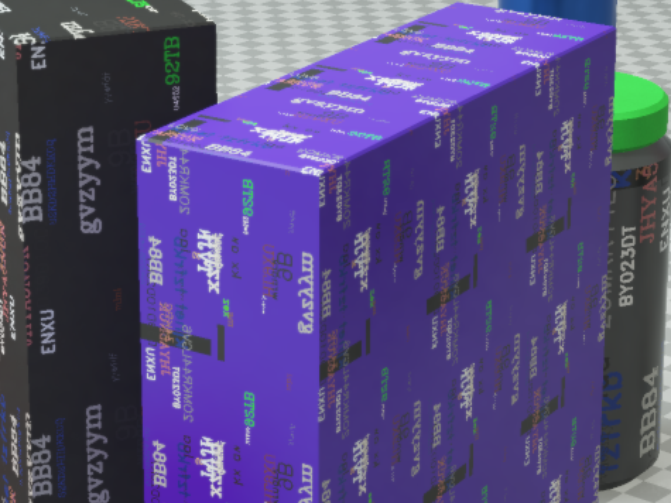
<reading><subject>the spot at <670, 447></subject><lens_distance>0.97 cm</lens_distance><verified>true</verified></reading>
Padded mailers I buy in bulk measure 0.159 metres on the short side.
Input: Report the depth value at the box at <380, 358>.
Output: ~0.673 metres
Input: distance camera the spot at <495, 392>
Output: ~0.737 metres
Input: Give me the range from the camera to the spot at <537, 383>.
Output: ~0.761 metres
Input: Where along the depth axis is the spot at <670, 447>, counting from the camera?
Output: Roughly 0.974 metres. The 0.97 cm figure must have the wrong number or unit.
